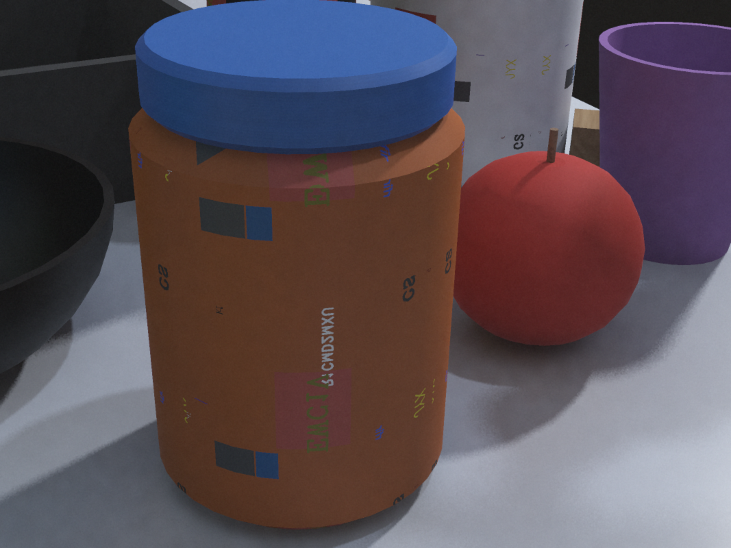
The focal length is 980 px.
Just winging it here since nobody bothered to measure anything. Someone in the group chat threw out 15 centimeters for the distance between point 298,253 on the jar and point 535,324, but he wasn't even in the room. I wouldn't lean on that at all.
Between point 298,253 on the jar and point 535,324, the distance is 11.4 centimeters.
